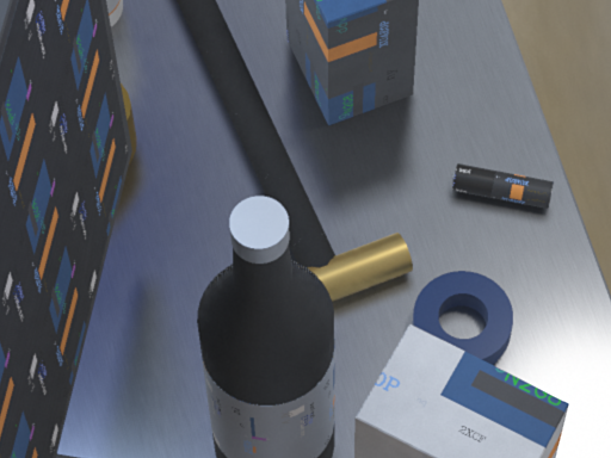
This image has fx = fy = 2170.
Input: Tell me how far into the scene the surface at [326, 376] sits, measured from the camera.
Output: Roughly 122.7 centimeters.
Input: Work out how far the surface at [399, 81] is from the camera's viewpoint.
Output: Roughly 145.4 centimeters.
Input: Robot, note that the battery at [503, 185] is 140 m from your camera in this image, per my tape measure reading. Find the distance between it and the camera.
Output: That 140 m doesn't fit this picture. I'd estimate 142.6 centimeters.
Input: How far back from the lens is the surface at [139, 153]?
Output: Roughly 146 centimeters.
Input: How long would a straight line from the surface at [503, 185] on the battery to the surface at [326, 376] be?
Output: Roughly 25.7 centimeters.
